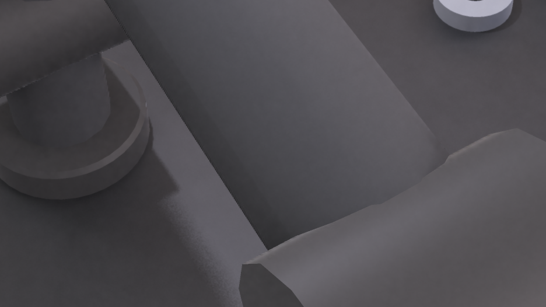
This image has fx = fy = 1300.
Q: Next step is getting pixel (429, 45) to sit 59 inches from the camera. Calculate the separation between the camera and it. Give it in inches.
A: 45 inches
